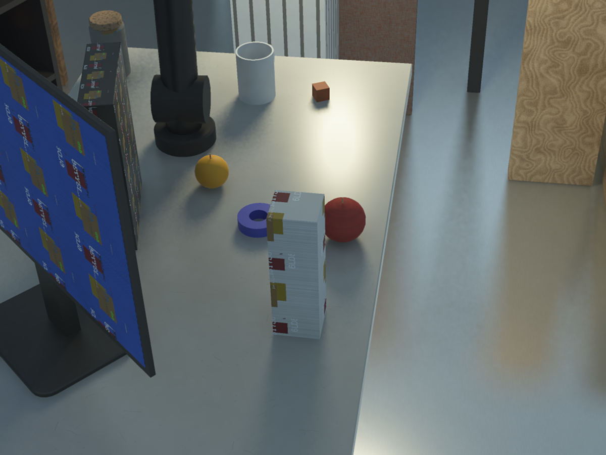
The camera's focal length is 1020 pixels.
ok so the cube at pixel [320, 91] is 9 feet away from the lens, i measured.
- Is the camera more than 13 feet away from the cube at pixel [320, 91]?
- No.
